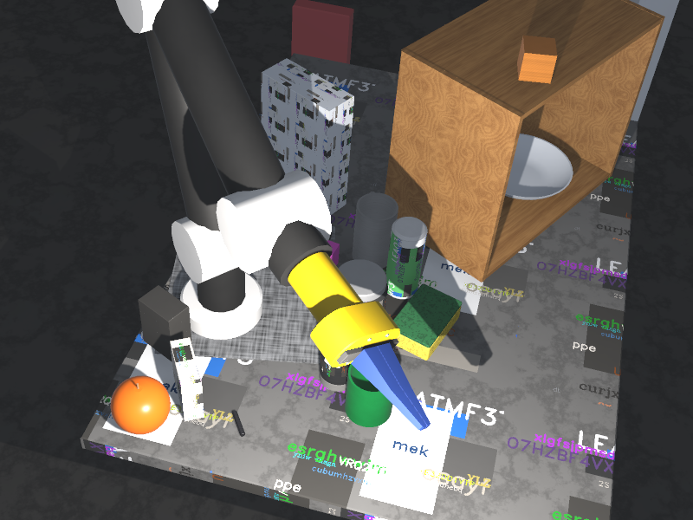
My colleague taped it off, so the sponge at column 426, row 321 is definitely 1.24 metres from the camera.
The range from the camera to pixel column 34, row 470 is 1.91 metres.
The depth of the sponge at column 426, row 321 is 1.24 metres.
